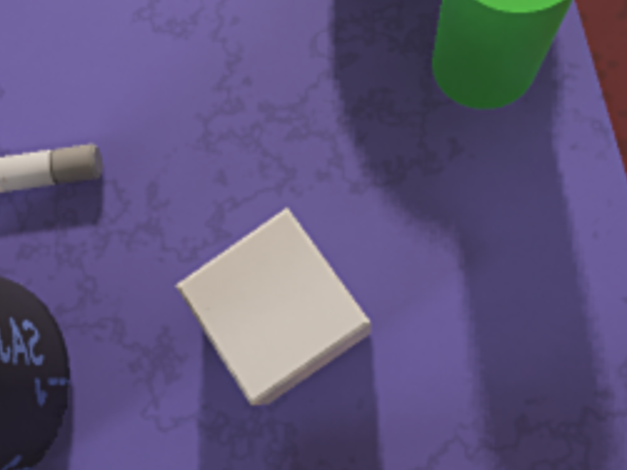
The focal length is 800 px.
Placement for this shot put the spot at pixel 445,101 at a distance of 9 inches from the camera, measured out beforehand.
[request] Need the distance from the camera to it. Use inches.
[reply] 9
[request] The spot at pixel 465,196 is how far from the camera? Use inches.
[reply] 9
